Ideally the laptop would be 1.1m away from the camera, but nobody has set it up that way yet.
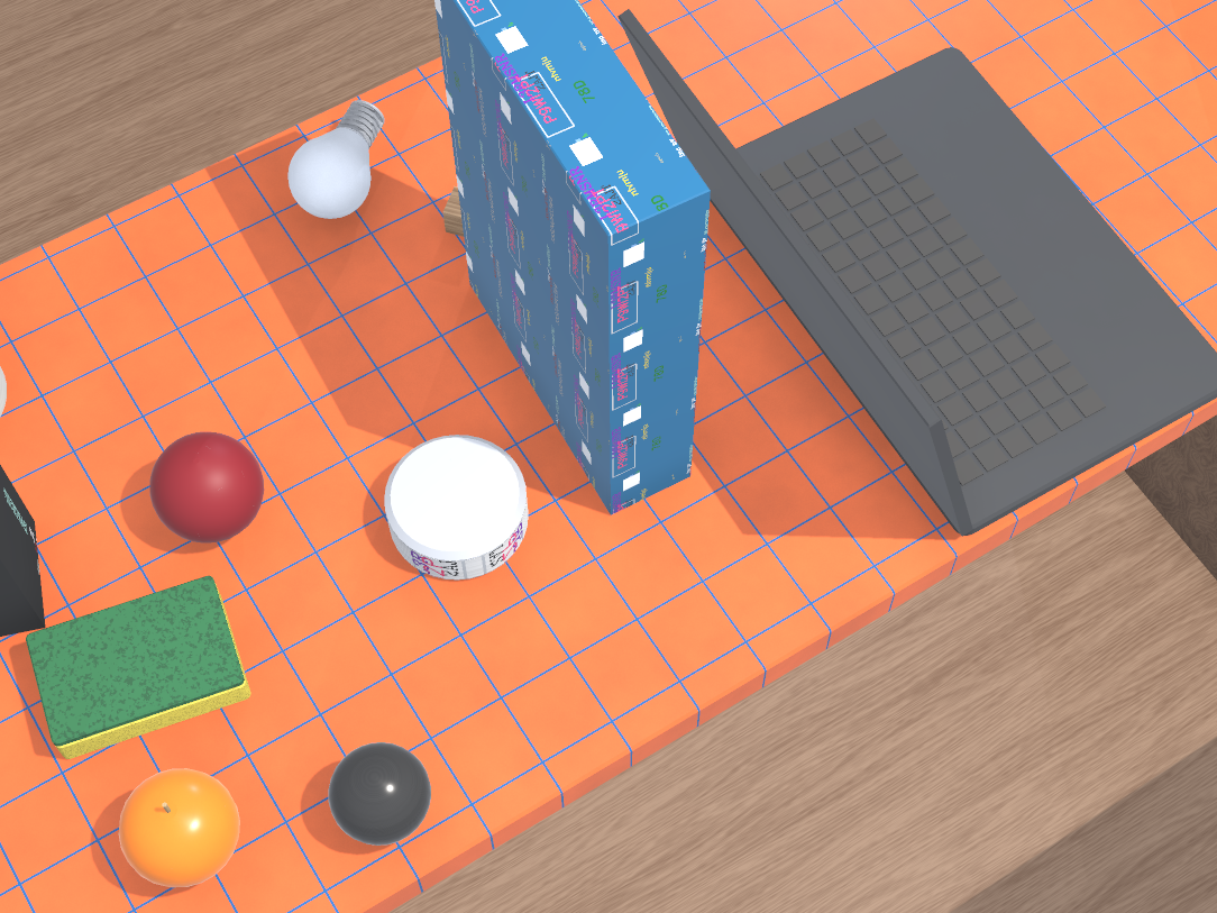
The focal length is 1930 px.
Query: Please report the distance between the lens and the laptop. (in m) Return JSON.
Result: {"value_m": 1.25}
